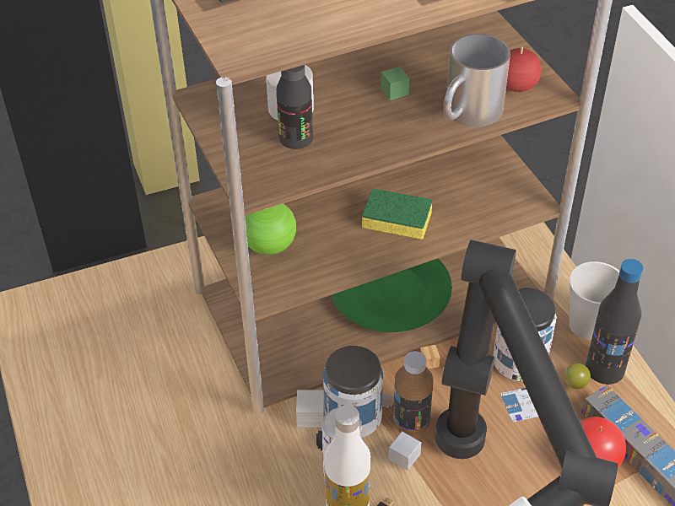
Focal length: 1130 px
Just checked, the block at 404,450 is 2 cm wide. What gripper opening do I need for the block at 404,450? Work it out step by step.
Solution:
Physical size = 2.0 cm (from the question)
There's nothing to calculate: the width is 2.0 cm.
